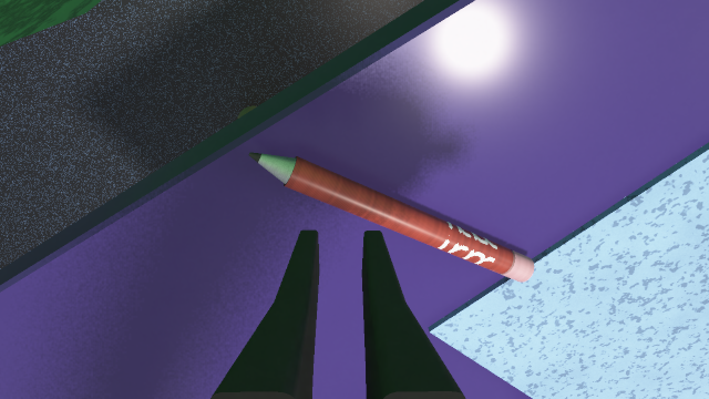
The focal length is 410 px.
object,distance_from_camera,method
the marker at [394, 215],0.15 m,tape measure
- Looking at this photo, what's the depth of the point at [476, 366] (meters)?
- Around 0.225 m.
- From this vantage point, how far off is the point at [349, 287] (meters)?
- Around 0.185 m.
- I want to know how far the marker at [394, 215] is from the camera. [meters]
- 0.15 m.
